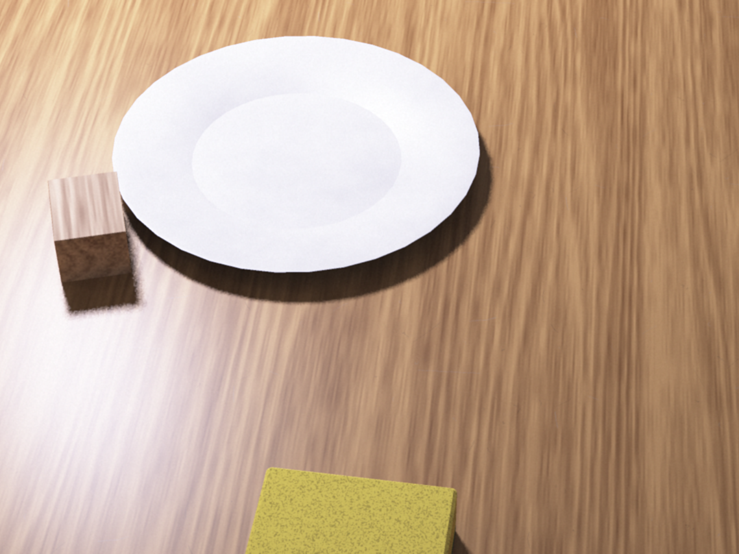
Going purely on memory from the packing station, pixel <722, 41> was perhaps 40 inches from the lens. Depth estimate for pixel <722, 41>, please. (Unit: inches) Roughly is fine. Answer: 52
